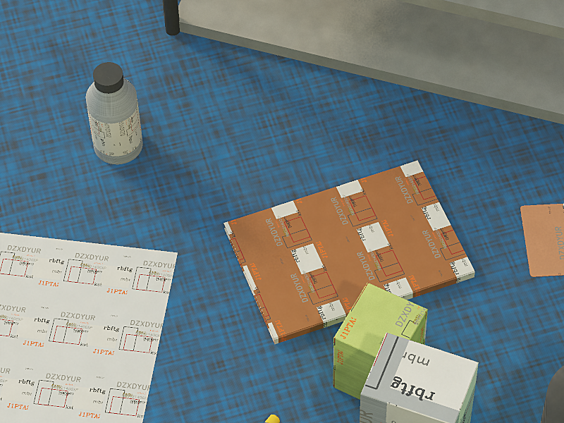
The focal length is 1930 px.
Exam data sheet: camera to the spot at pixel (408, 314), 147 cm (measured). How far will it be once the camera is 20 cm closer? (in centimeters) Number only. 127
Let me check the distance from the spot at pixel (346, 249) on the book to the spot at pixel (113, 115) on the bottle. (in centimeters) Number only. 22
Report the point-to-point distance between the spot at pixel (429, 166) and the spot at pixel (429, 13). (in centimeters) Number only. 16
